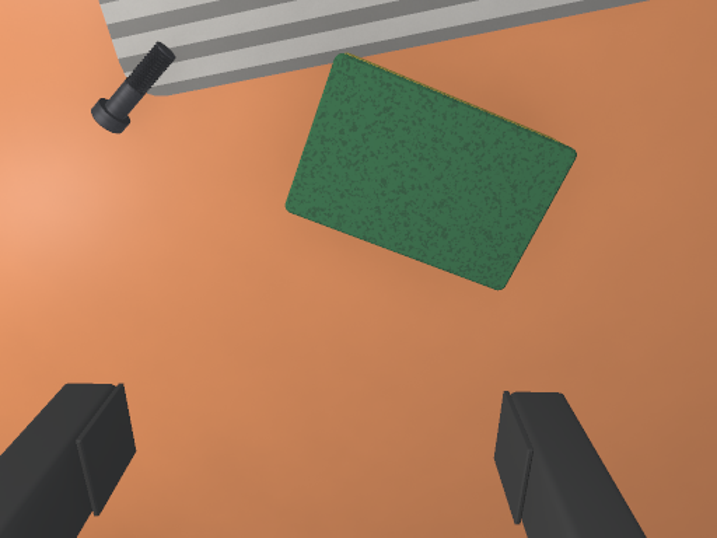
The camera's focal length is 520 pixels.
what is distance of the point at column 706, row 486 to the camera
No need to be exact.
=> Approximately 13 inches.
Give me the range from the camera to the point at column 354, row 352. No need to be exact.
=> Approximately 11 inches.
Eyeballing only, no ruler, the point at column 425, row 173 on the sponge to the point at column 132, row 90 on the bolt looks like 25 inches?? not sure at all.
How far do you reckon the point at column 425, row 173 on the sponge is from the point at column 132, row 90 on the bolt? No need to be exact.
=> Approximately 5 inches.
